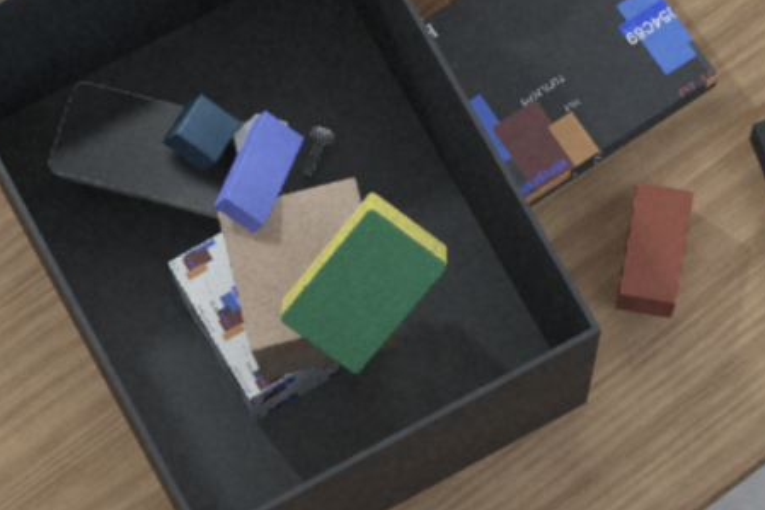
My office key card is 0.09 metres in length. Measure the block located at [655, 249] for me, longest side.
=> 0.09 metres
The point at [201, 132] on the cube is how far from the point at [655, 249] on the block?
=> 0.34 metres
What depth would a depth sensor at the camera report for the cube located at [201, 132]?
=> 2.33 metres
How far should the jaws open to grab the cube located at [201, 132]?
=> 0.04 metres
